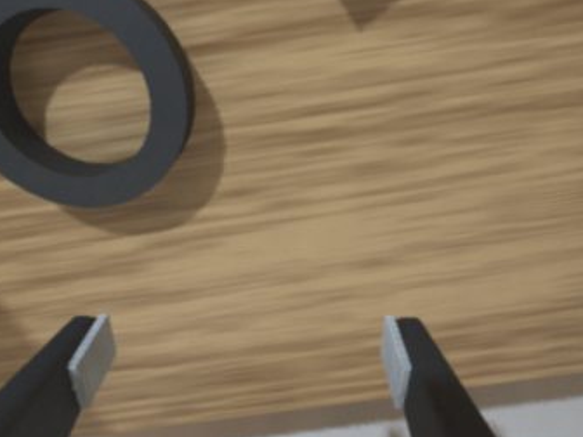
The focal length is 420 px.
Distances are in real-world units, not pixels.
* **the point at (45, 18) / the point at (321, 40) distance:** 0.134 m
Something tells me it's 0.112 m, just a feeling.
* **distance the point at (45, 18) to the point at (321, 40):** 0.134 m
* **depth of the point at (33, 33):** 0.209 m
